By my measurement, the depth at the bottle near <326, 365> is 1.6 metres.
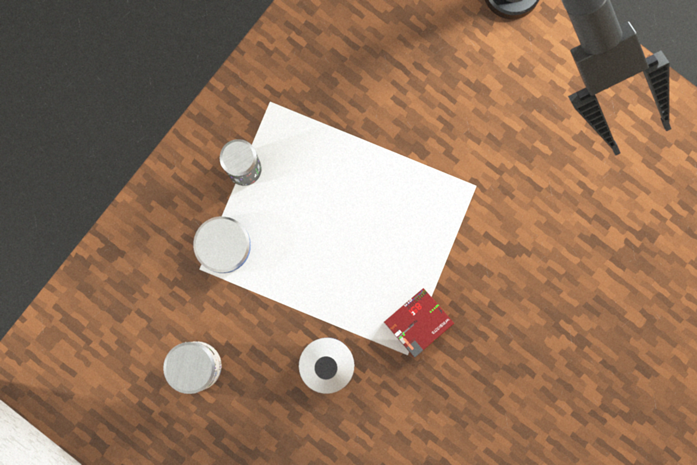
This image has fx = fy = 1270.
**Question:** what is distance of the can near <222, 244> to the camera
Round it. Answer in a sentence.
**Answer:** The depth is 1.9 metres.

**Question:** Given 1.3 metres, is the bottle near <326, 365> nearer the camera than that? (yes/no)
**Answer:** No.

